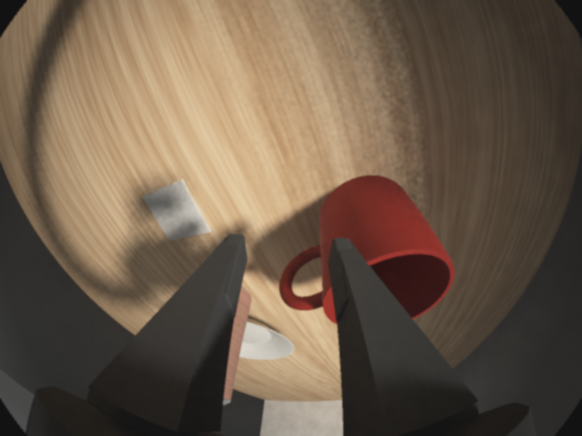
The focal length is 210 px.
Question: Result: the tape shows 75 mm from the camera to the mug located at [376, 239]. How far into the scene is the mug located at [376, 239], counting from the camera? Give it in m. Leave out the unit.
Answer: 0.075

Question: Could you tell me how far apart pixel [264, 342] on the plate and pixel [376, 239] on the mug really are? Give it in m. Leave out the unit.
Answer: 0.258

